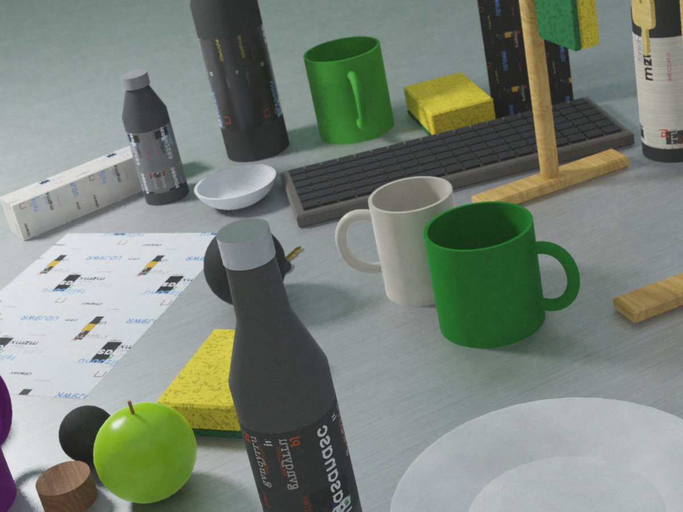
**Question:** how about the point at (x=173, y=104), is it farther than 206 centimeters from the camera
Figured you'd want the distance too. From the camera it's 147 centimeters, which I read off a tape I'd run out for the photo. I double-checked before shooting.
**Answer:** nope

